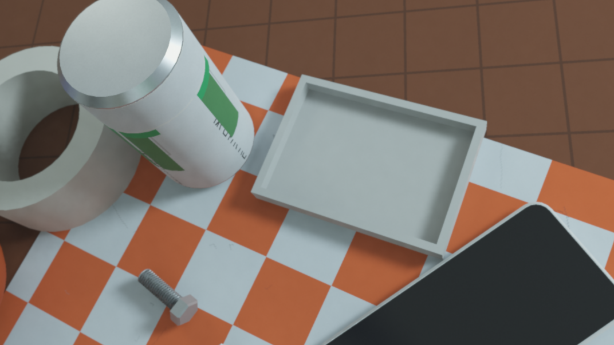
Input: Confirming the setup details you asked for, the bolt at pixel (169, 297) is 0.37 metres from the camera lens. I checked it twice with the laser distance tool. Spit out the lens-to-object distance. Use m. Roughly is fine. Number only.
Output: 0.37
